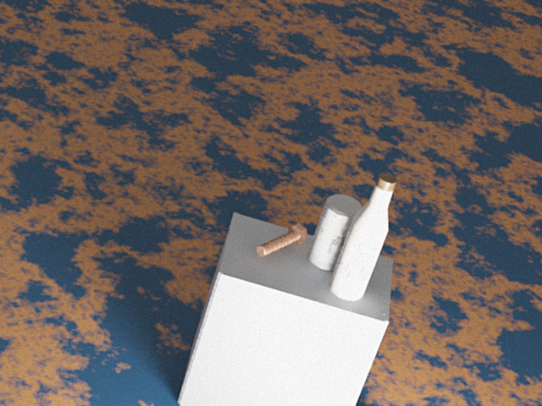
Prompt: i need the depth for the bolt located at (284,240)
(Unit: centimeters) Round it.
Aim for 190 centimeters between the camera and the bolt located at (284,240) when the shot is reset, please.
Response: Estimated at 250 centimeters.

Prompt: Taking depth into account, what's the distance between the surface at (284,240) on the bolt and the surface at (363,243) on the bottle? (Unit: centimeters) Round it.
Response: roughly 17 centimeters

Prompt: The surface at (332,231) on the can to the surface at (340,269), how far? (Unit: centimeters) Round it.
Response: Close to 7 centimeters.

